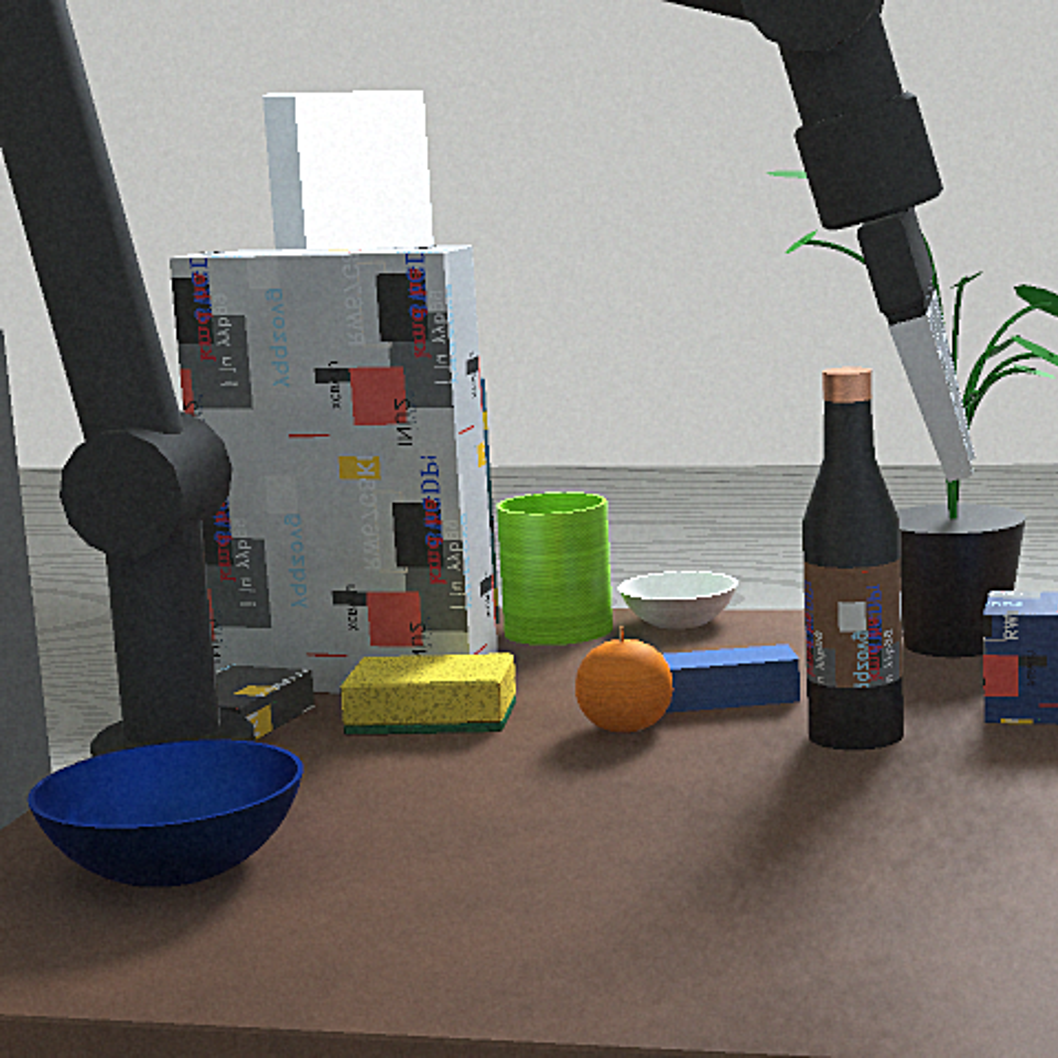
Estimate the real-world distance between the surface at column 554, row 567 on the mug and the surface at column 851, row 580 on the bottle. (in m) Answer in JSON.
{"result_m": 0.347}

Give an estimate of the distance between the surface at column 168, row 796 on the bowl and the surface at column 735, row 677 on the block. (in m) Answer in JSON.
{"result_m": 0.381}

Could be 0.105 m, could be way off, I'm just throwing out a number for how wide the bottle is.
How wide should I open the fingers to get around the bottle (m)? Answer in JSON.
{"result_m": 0.059}

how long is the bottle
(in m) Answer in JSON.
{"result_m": 0.233}

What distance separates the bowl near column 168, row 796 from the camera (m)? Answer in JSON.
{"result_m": 1.167}

